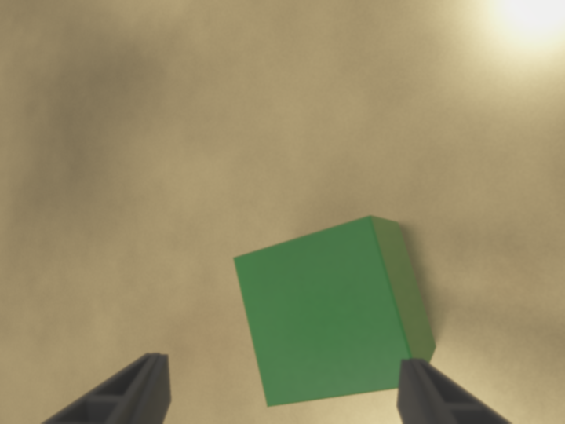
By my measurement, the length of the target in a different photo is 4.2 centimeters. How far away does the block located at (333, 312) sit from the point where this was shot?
~11.5 centimeters
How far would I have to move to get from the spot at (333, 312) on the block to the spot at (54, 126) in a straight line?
~19.8 centimeters
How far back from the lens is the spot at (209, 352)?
~18.3 centimeters
